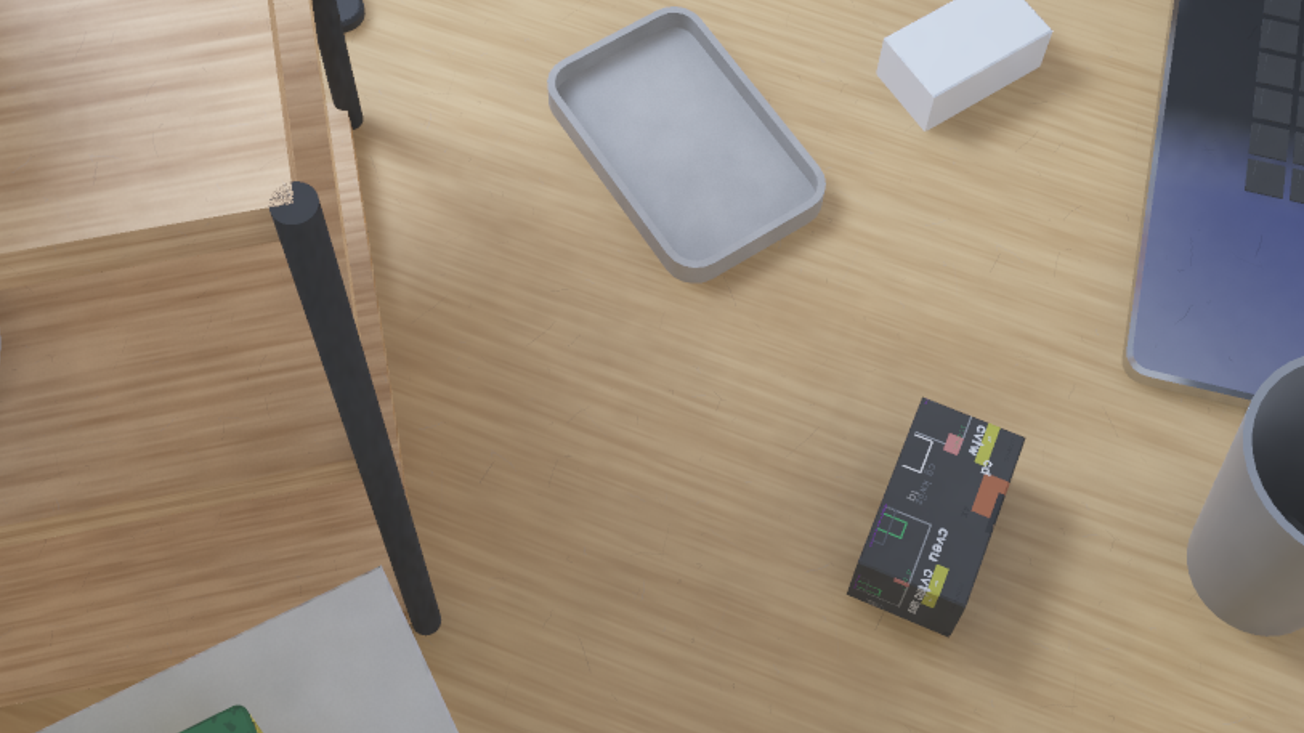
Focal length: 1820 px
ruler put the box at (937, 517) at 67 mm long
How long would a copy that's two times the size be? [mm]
134 mm

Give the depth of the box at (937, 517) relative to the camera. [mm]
~569 mm

